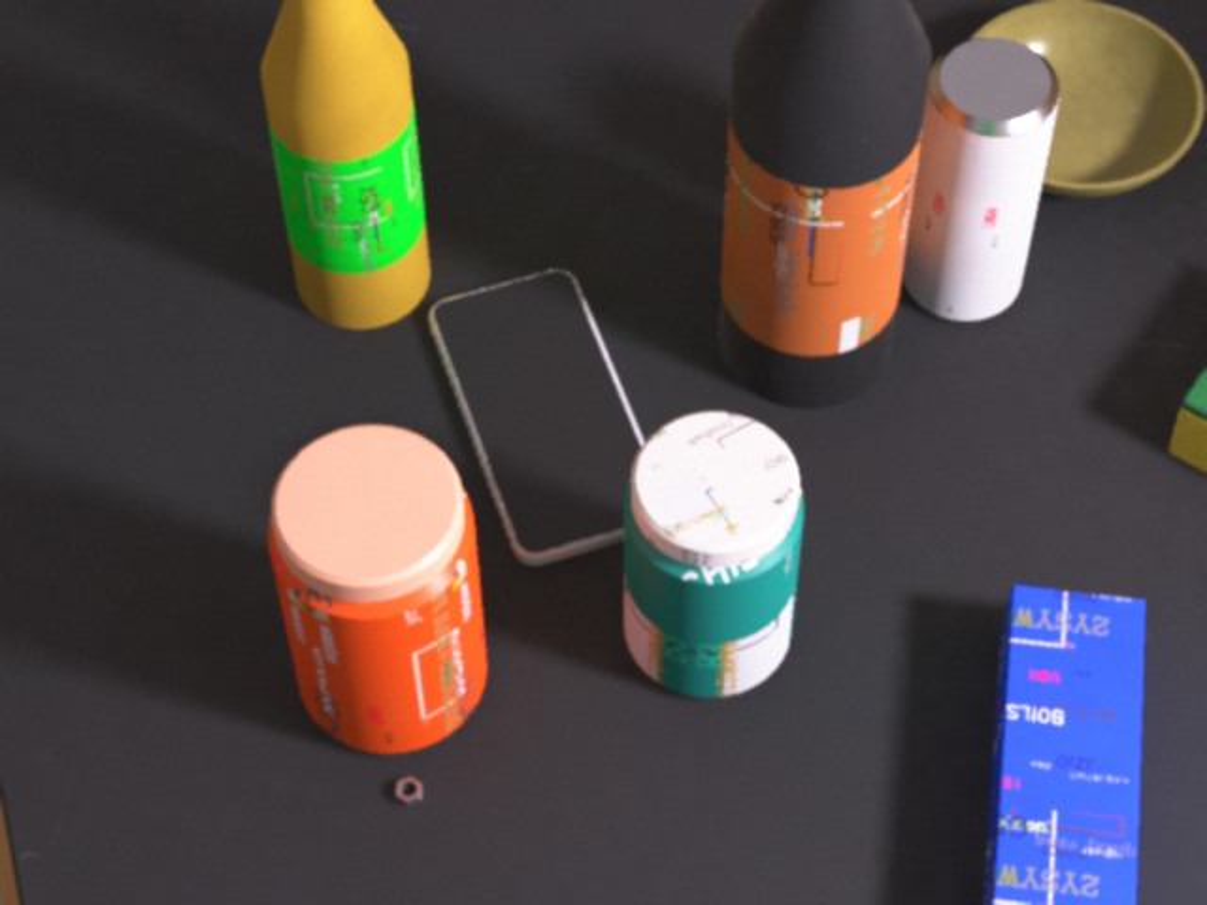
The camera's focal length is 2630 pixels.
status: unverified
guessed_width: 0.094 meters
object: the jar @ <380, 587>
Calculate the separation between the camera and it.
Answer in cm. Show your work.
Actual size ≈ 7.3 cm
Edge pixels: (283, 608), (475, 569)
Size in the image = √((475 - 283)² + (608 - 569)²) = 196 px
Depth = focal length × actual size / size in the image = 2630 × 7.3 / 196 = 98.0 cm
